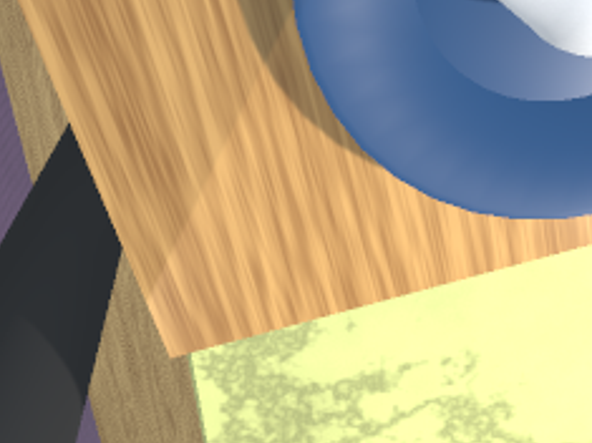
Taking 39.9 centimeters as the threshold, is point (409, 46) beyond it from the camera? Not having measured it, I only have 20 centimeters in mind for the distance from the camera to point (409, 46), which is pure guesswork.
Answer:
No.
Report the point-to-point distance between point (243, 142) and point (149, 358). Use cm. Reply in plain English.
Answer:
Roughly 124.2 centimeters.
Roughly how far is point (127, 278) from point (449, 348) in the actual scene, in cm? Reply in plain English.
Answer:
110.2 centimeters or so.
